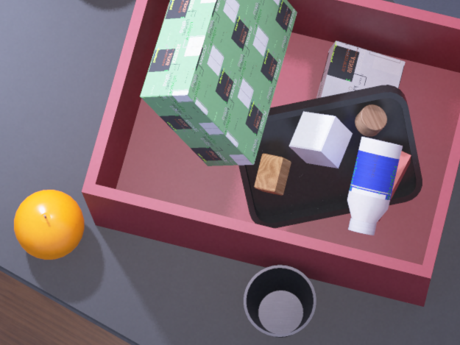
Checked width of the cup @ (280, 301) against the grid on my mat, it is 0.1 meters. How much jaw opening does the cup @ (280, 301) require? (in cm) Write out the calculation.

True size ≈ 10.0 cm (as stated)
Answer: 10.0 cm
